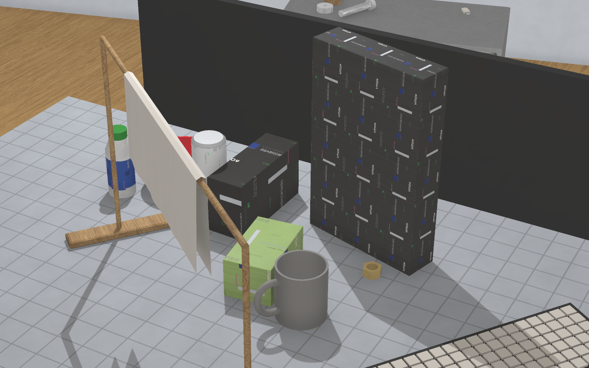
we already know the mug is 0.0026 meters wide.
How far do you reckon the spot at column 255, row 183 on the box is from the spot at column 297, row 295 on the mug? 0.26 meters
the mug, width About 0.1 meters, going by the photo. Is 0.0026 meters a typo?
